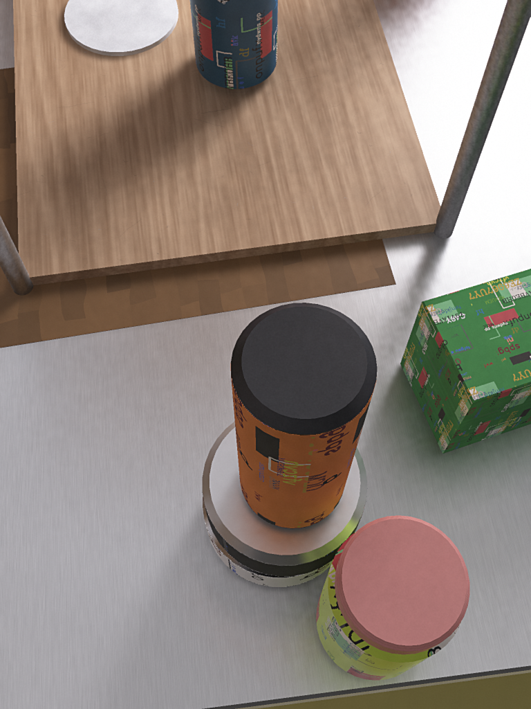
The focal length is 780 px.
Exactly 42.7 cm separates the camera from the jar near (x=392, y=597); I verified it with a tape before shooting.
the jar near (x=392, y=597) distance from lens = 42.7 cm
